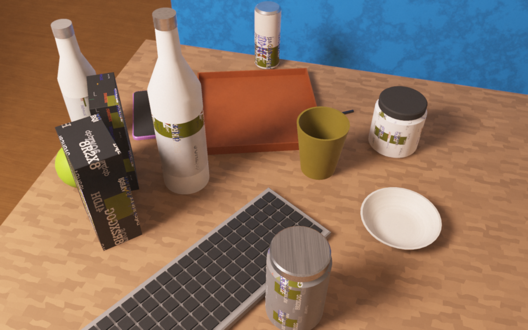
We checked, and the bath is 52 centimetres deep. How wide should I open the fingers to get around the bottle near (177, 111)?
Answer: about 7.3 centimetres
